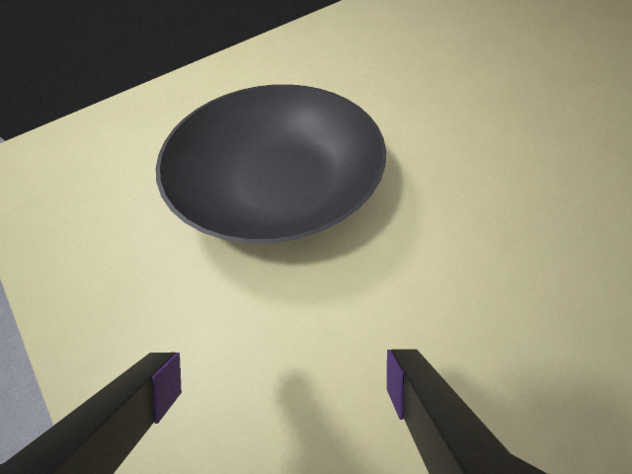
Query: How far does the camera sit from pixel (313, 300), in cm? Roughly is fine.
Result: 17
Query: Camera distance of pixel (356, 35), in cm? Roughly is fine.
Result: 37
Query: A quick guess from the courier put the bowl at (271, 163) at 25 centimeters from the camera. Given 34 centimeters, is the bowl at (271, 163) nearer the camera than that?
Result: Yes.
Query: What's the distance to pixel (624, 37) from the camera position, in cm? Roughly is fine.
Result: 36
